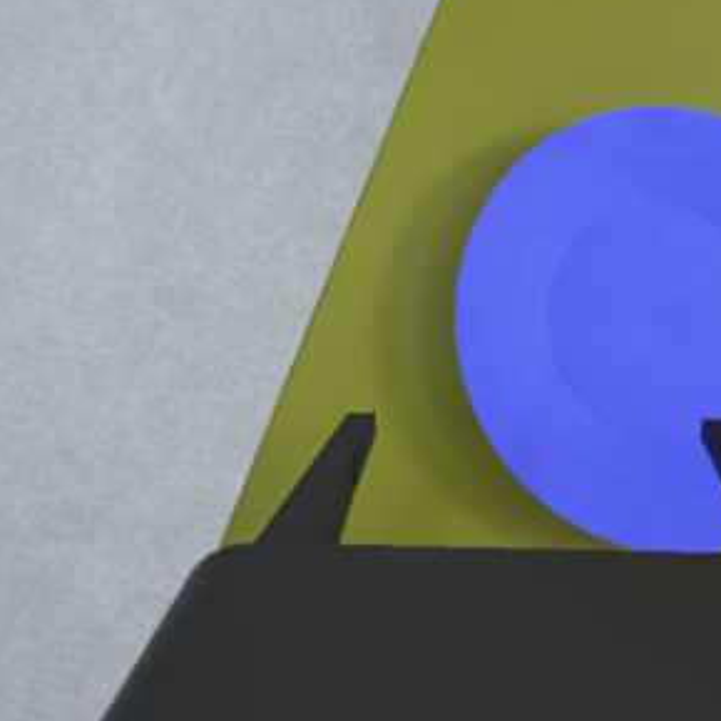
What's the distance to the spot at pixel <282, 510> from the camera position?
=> 0.145 m
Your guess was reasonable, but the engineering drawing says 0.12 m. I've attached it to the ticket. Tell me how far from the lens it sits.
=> 0.12 m
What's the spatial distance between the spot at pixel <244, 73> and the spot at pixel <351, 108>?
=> 0.152 m
